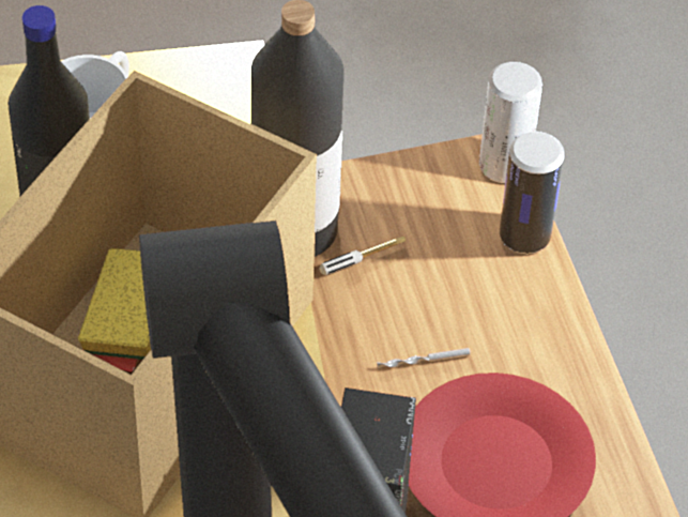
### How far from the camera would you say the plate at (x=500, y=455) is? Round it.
2.1 m or so.

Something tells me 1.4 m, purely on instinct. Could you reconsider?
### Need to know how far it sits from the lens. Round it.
Somewhere near 2.1 m.

